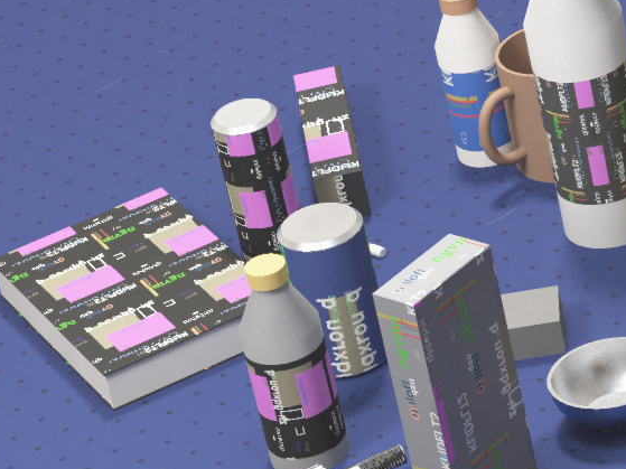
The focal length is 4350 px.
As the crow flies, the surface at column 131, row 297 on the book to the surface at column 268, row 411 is 0.26m.
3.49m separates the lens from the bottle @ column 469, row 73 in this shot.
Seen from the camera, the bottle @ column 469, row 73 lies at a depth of 3.49m.
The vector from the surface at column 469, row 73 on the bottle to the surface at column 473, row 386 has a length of 0.49m.
